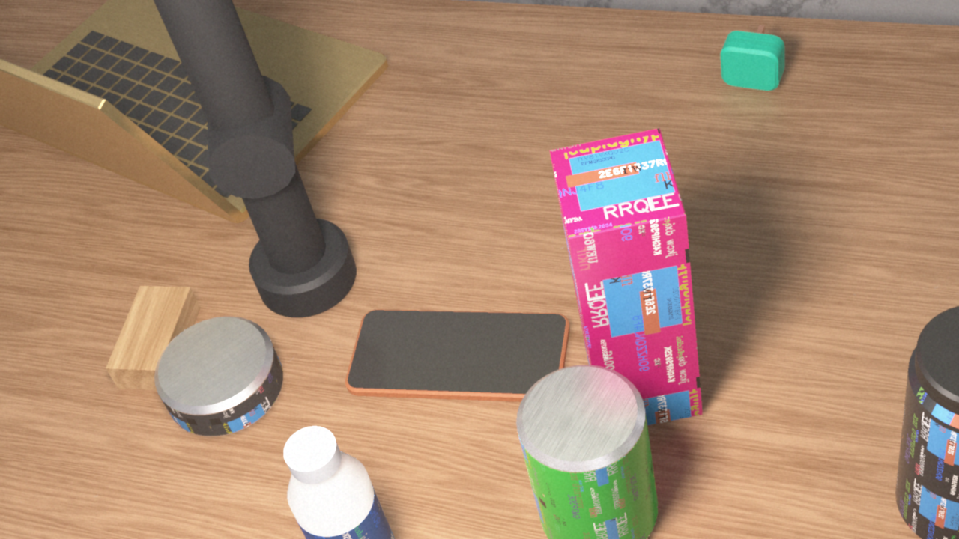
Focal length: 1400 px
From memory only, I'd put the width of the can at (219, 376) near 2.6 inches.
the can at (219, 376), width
about 3.3 inches
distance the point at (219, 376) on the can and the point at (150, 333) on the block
about 3.2 inches
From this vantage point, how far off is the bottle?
about 31.1 inches
